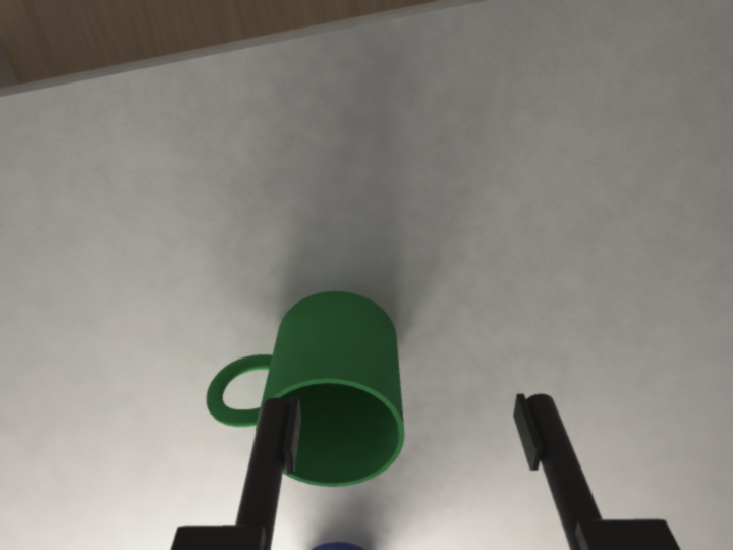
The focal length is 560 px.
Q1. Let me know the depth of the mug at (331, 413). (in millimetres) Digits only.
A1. 380

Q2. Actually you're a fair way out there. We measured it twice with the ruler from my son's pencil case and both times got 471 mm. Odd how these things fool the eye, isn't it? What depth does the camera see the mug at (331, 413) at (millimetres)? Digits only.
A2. 471

